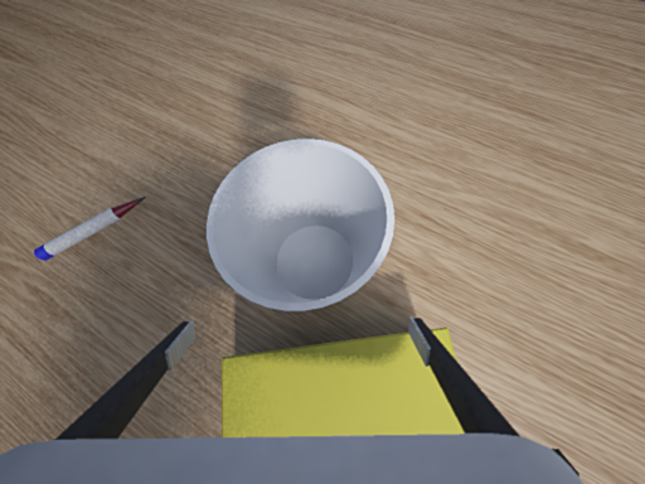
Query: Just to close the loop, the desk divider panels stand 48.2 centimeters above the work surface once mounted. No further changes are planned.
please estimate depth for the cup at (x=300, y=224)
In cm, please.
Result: About 20 centimeters from the camera.
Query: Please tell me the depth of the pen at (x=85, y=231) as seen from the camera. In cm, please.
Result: Around 21.1 centimeters.
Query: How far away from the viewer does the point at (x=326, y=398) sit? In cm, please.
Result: The point at (x=326, y=398) sits about 12.5 centimeters away.
